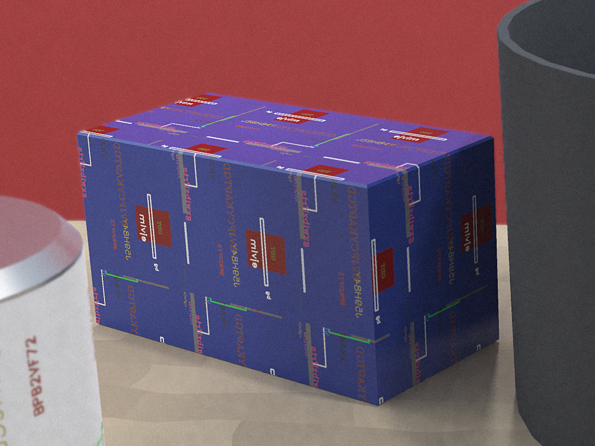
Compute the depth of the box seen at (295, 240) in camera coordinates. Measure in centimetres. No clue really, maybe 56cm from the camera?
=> 52
